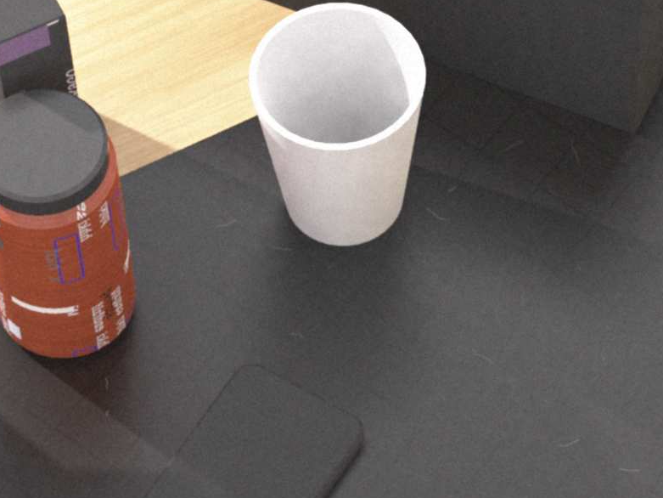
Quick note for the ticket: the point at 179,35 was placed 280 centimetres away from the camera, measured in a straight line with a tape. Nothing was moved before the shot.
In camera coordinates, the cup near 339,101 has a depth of 271 centimetres.
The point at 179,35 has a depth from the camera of 280 centimetres.
